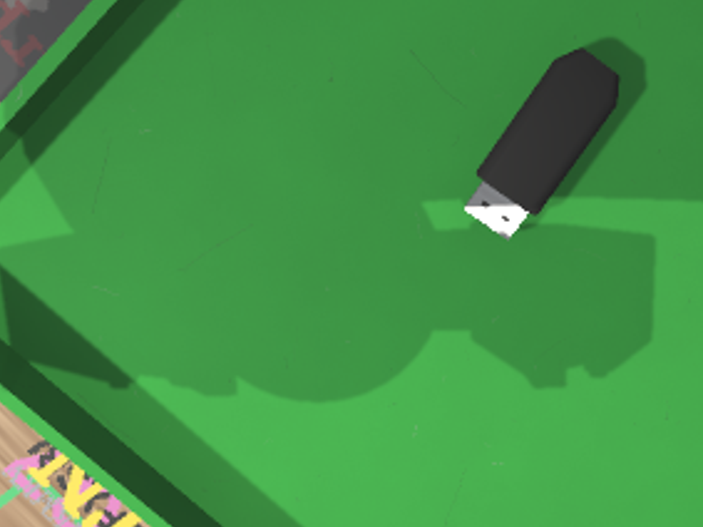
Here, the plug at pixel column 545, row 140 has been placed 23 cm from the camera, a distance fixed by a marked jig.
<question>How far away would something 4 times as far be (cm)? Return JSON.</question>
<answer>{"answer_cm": 92}</answer>
